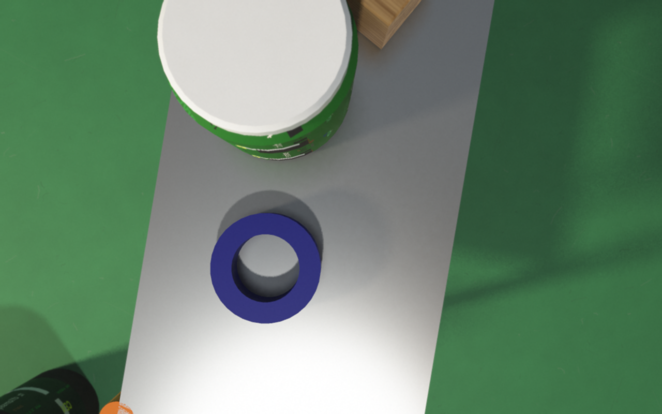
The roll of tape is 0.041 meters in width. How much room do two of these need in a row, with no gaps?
0.082 meters
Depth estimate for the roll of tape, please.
0.258 meters
